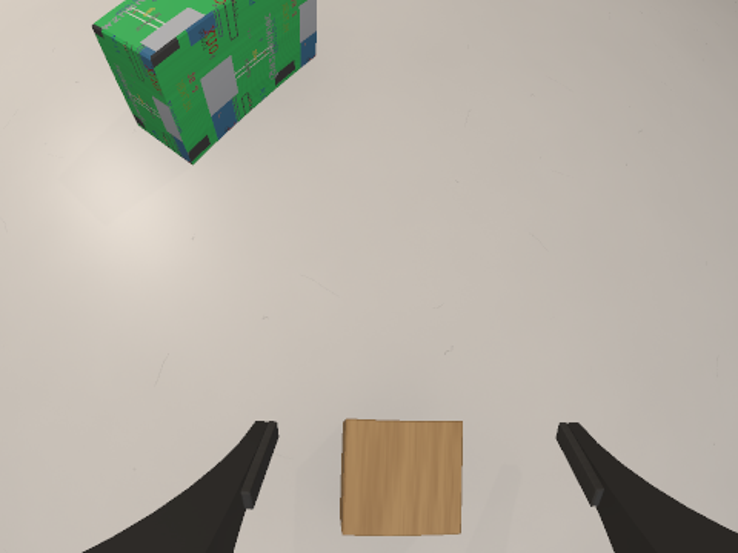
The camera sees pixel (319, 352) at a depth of 14.3 centimeters.
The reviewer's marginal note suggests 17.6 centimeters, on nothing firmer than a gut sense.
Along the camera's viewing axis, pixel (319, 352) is 14.3 centimeters out.
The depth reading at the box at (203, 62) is 13 centimeters.
